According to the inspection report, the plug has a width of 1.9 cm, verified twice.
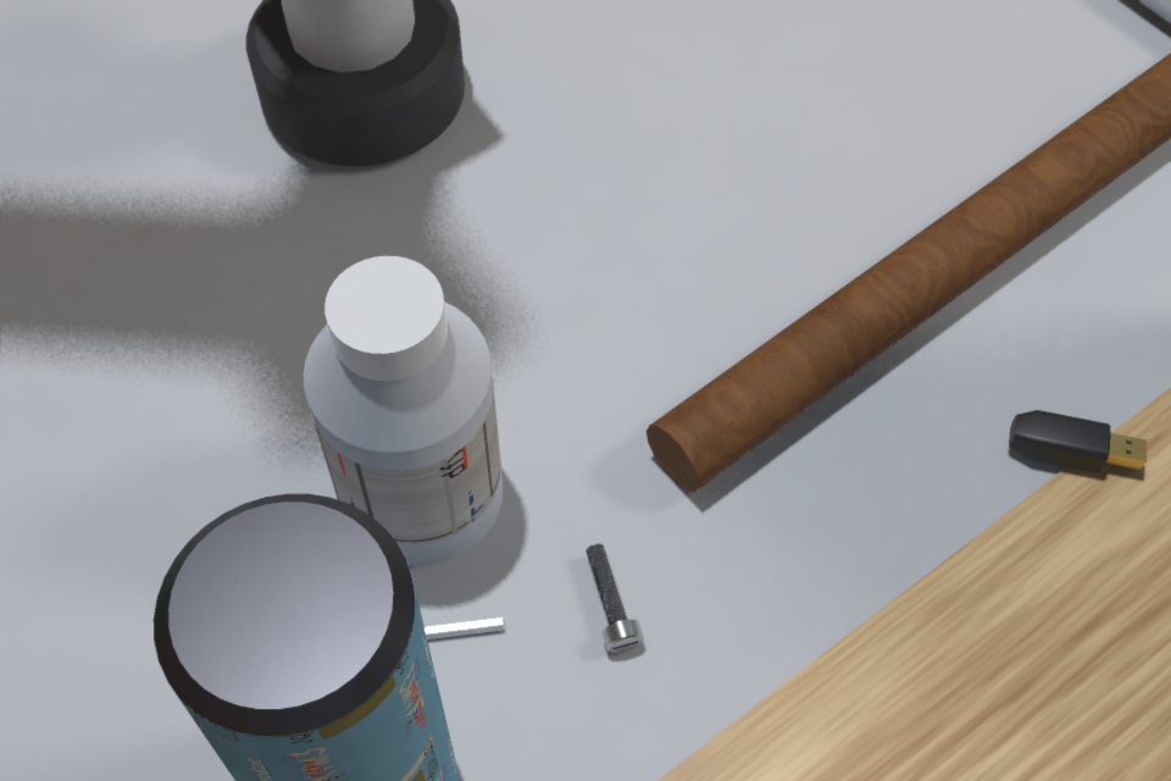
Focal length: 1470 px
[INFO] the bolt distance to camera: 53.1 cm.
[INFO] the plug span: 5.2 cm.
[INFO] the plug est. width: 1.9 cm.
